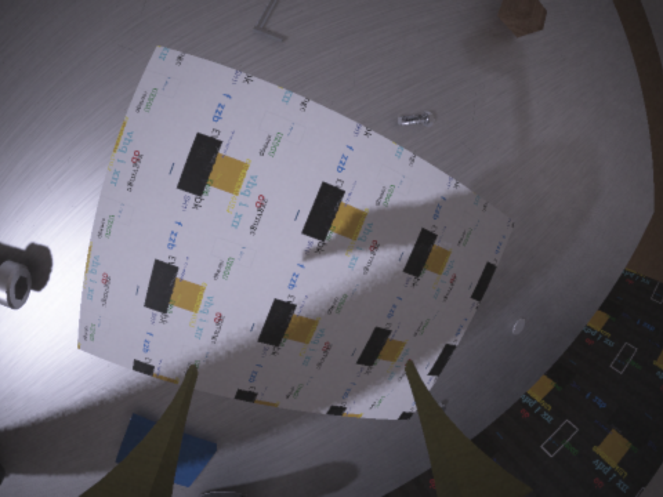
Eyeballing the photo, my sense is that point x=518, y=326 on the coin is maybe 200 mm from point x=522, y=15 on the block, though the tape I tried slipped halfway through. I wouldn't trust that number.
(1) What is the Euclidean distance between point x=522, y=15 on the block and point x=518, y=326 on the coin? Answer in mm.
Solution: 293
